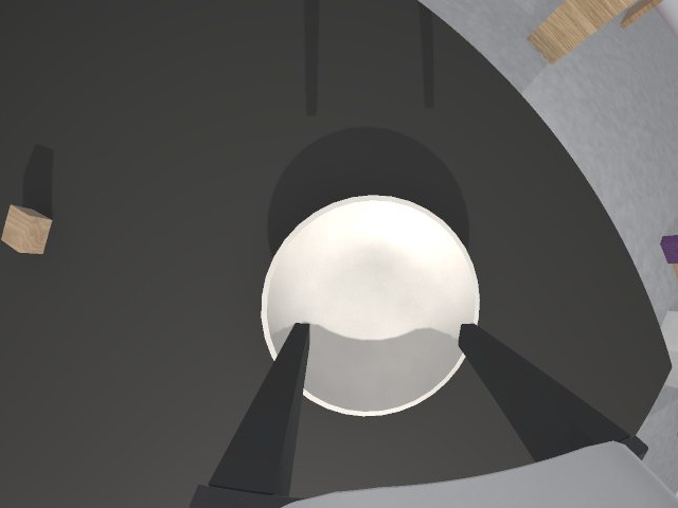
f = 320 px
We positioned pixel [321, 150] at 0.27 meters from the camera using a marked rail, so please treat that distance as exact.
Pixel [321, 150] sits 0.27 meters from the camera.
